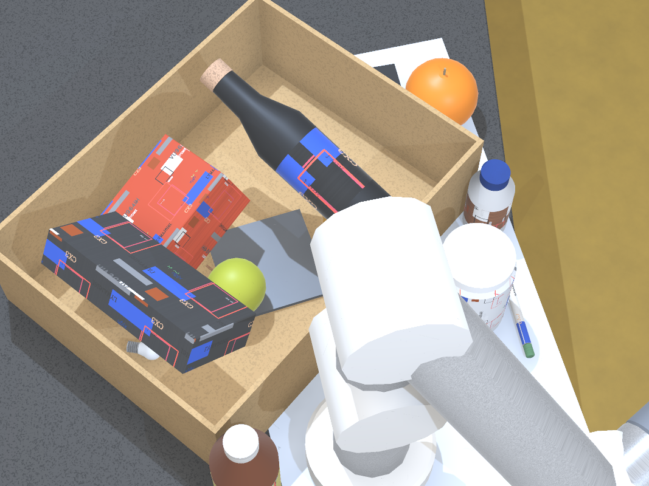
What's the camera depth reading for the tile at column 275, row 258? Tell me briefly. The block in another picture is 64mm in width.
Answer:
About 1275mm.
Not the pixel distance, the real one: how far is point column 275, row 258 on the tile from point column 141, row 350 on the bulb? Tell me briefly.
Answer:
Roughly 171mm in a straight line.
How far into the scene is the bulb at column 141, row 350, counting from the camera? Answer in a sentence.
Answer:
It's about 1212mm away.
